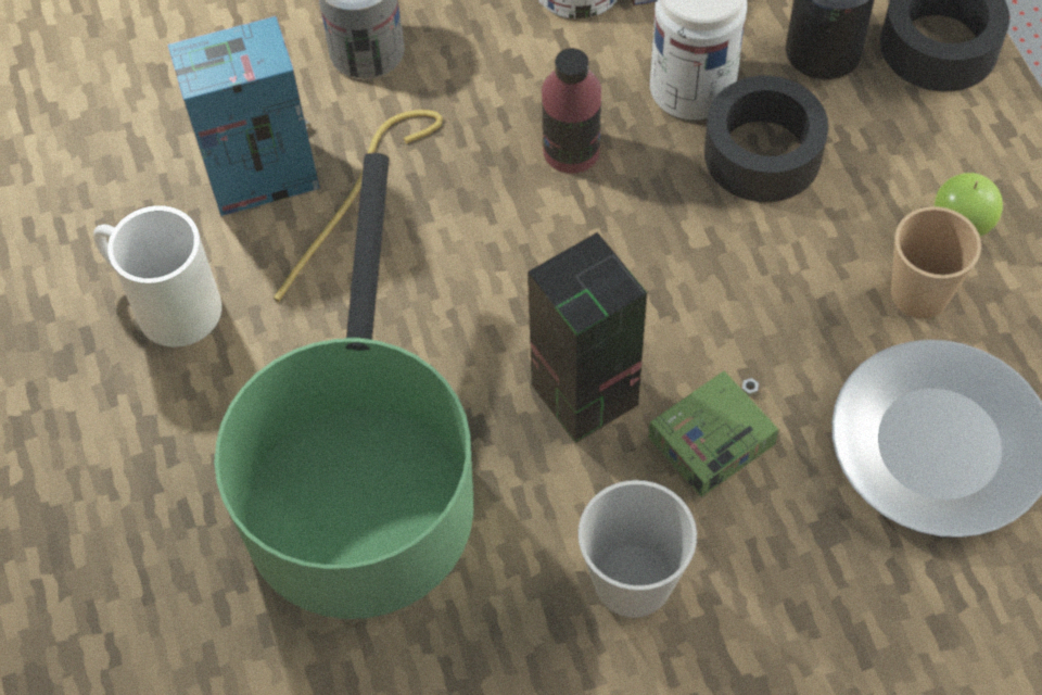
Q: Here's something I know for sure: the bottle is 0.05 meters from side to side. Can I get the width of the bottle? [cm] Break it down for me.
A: Physical span: about 5.0 cm, as given
So the width is 5.0 cm.
